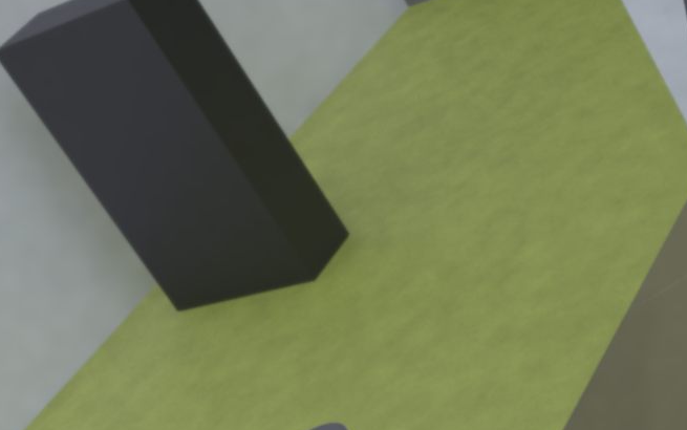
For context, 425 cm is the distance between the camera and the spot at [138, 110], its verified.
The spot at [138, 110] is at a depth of 425 cm.
